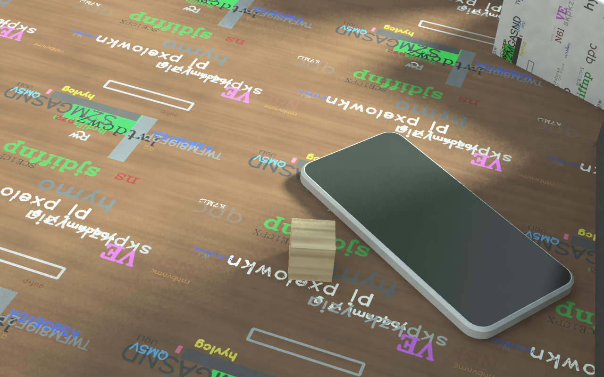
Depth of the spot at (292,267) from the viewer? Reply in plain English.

That's 0.551 m.

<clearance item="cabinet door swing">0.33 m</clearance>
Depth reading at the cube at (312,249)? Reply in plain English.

I'd say 0.543 m.

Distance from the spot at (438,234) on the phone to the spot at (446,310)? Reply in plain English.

I'd say 0.052 m.

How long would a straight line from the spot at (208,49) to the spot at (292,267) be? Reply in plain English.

I'd say 0.212 m.

